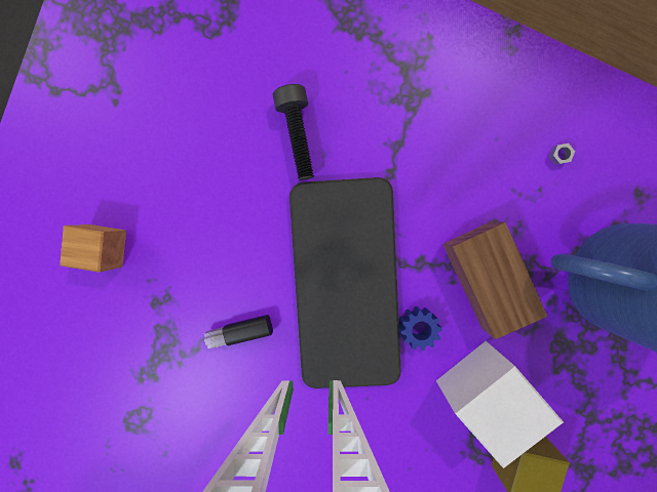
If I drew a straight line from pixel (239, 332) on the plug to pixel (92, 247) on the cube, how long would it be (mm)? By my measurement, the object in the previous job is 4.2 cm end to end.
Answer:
about 114 mm
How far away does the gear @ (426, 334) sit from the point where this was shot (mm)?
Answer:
about 262 mm
